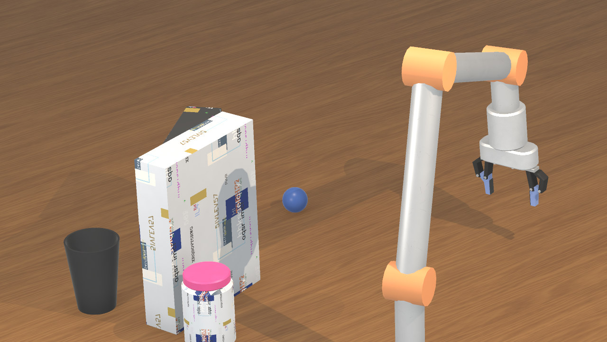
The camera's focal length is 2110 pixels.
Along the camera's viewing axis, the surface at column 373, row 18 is 14.3 ft out.
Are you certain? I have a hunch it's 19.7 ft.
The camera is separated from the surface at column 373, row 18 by 14.3 ft.
